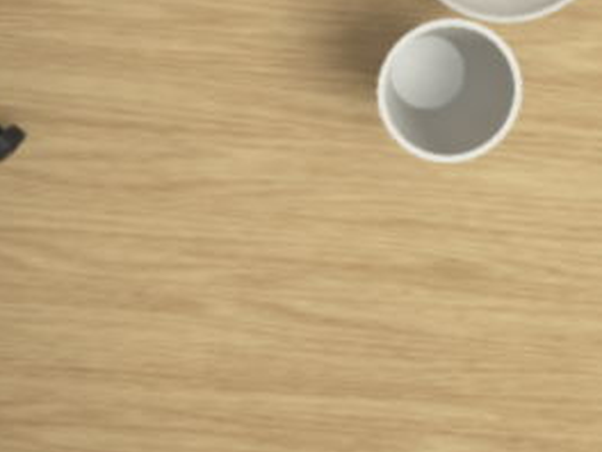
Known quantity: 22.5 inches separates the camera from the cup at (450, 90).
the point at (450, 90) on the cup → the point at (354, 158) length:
3.7 inches
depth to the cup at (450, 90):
22.5 inches
